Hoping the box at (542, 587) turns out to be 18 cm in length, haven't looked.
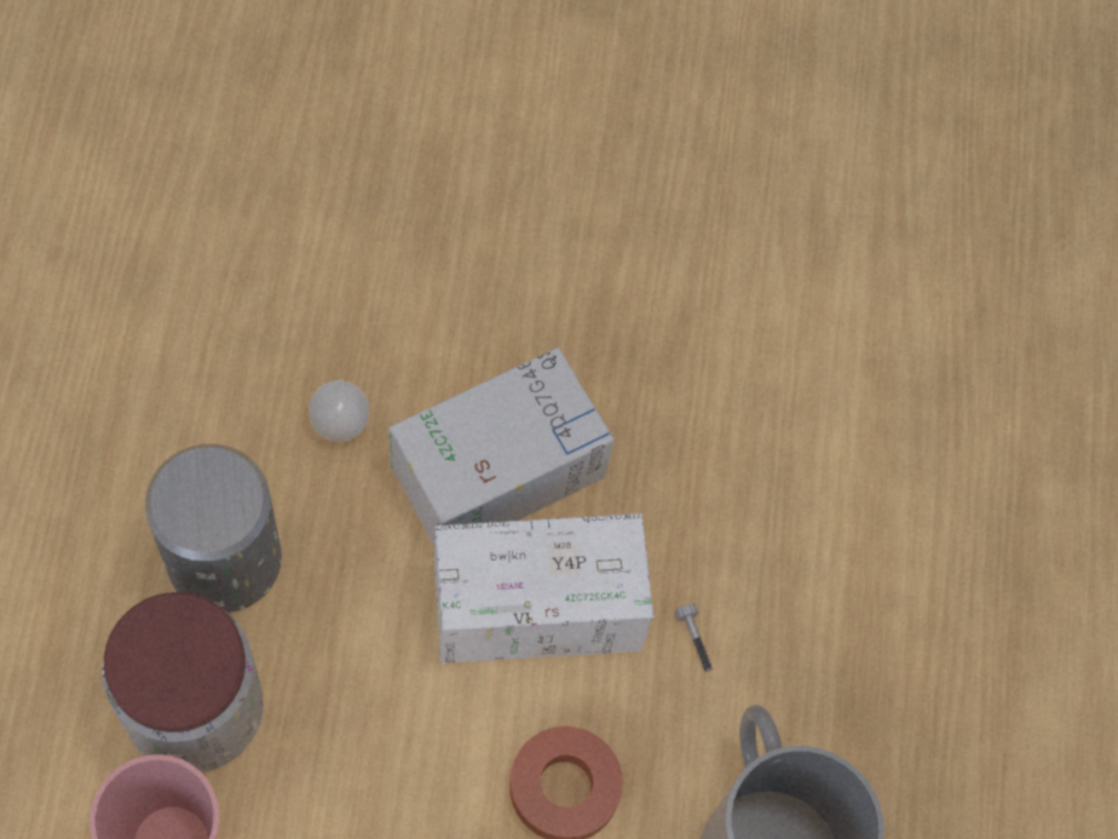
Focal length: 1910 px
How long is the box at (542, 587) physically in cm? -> around 12.7 cm
